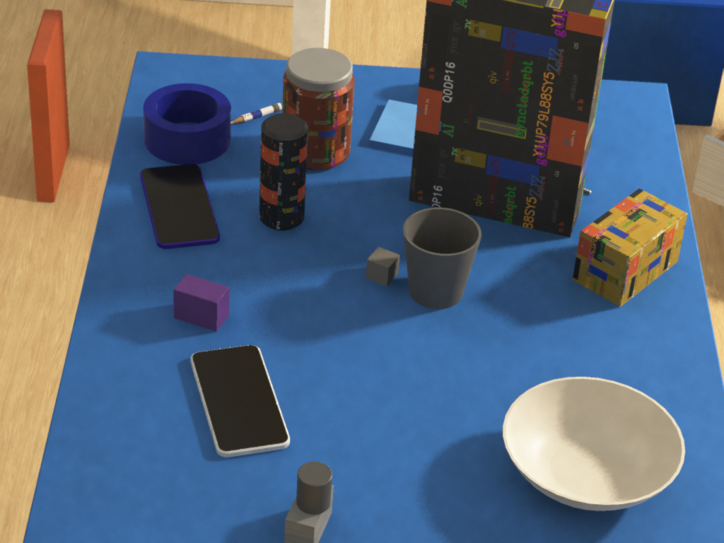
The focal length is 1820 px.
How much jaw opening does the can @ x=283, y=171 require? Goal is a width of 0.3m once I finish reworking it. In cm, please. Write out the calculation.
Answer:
Distance from the camera ≈ 206.8 cm
Edges: (260, 171), (306, 172)
Span in the image = sqrt((306 - 260)^2 + (172 - 171)^2) = 46 px
True span = distance from the camera * span in the image / focal length = 206.8 * 46 / 1820 = 5.2 cm
